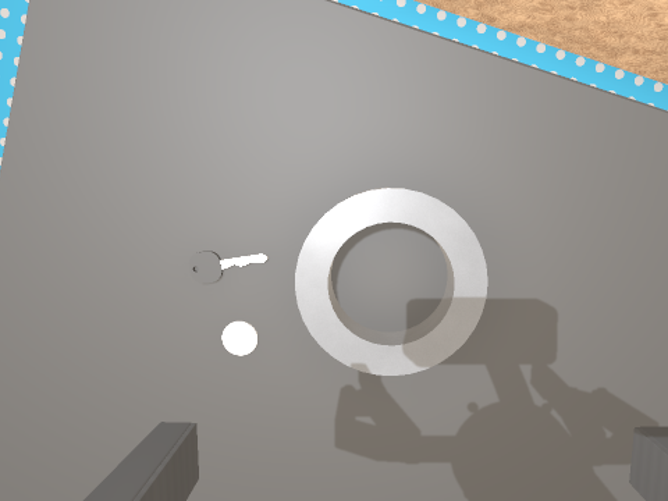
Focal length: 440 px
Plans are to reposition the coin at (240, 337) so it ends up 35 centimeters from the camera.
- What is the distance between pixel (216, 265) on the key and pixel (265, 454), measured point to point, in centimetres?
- 13.9 centimeters
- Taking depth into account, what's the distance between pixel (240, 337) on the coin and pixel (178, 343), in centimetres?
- 4.3 centimeters
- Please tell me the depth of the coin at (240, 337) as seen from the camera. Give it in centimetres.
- 29.6 centimeters
